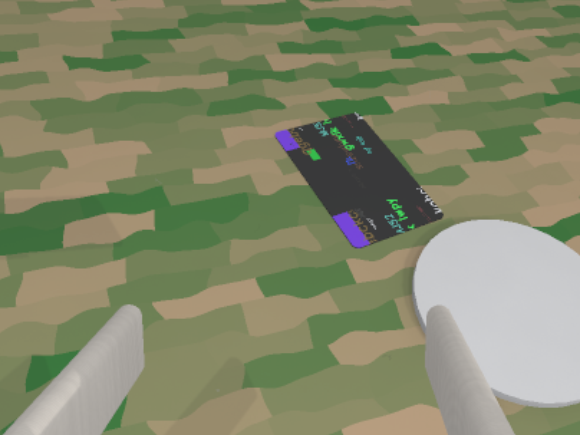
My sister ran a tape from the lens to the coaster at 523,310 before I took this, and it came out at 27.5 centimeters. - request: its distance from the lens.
27.5 centimeters
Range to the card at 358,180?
32.3 centimeters
